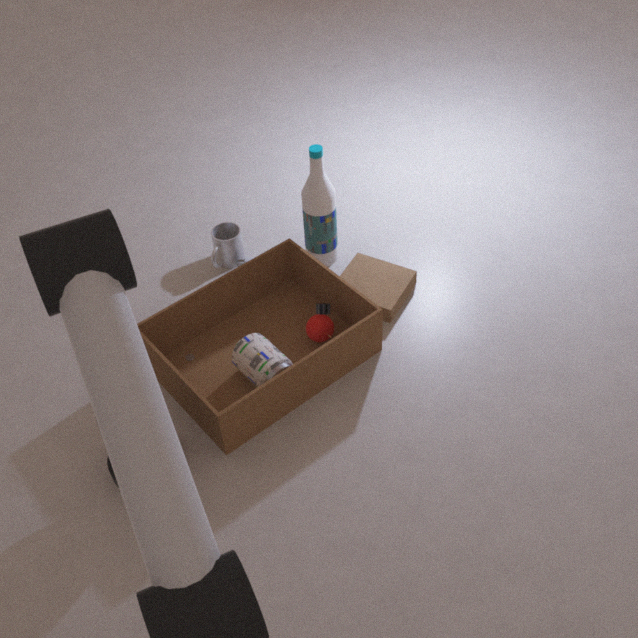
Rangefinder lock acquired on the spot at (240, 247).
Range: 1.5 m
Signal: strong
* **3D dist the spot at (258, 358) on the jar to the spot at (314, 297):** 0.2 m
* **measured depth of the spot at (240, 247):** 1.5 m
